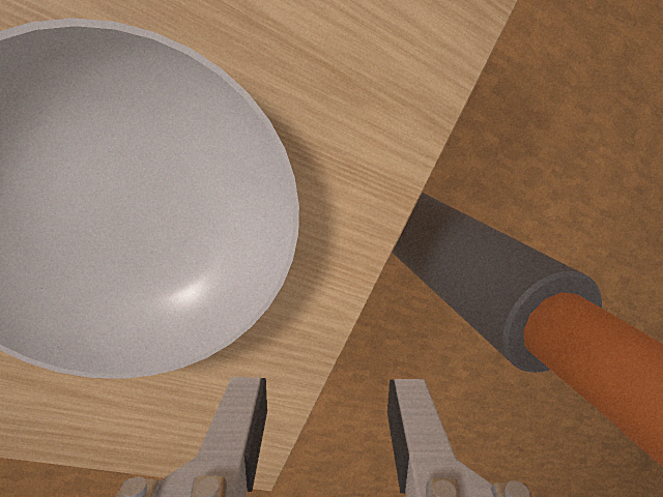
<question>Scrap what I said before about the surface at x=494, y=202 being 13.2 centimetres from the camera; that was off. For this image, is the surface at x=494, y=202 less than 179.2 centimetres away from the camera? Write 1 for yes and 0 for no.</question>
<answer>1</answer>
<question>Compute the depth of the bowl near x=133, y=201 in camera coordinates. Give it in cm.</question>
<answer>24.2 centimetres from the camera.</answer>
